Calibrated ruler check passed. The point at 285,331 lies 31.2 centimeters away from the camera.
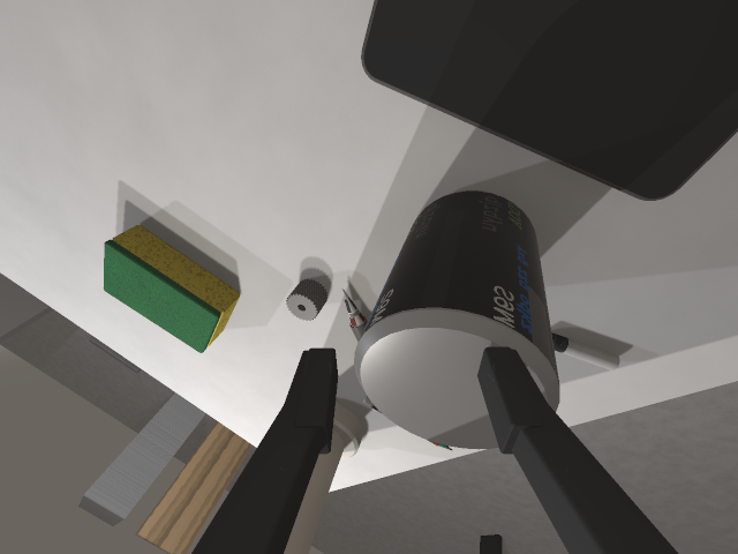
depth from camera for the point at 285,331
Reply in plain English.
It's 31.2 centimeters away.

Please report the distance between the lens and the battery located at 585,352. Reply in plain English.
21.3 centimeters from the camera.

